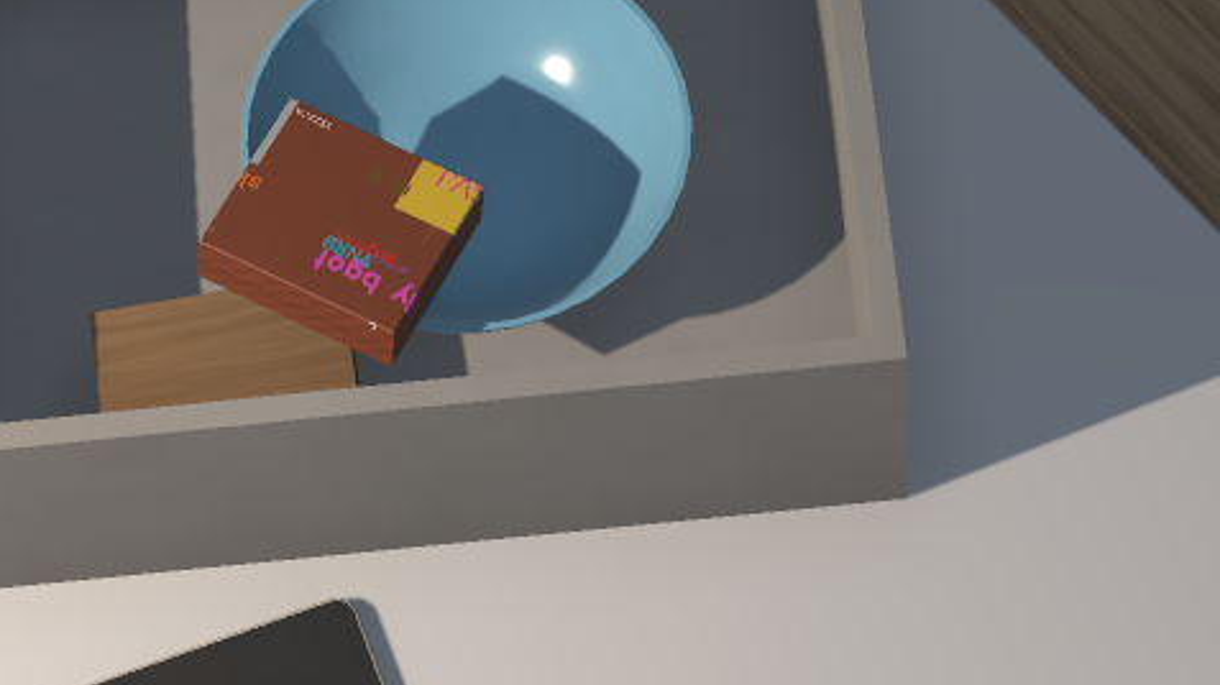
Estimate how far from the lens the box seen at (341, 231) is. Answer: That's 1.75 metres.
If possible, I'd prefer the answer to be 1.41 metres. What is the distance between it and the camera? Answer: The camera is 1.75 metres from the box seen at (341, 231).
